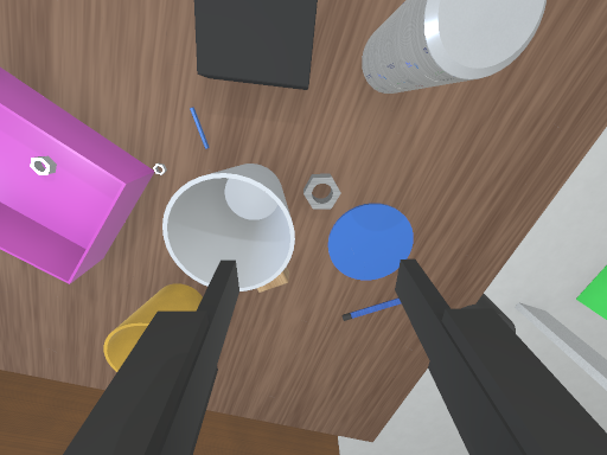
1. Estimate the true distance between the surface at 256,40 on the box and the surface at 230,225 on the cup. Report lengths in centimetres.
around 15.6 centimeters
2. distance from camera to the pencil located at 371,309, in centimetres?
around 33.9 centimeters
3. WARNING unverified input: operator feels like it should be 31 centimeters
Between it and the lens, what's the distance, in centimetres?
around 33.9 centimeters
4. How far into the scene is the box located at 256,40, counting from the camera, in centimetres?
around 20.3 centimeters
